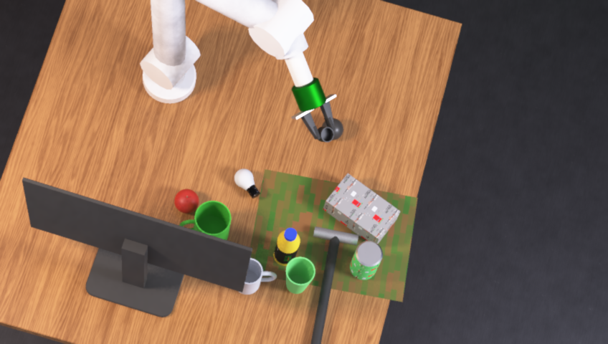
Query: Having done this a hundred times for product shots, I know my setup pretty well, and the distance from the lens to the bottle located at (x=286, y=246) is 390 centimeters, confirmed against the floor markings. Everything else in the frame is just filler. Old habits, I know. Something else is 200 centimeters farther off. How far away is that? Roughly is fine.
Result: 590 centimeters.
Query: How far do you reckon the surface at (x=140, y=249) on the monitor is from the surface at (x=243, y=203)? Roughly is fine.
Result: Roughly 43 centimeters.
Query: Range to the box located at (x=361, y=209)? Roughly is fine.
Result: Roughly 402 centimeters.
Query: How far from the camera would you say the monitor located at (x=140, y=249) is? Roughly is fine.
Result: Roughly 371 centimeters.
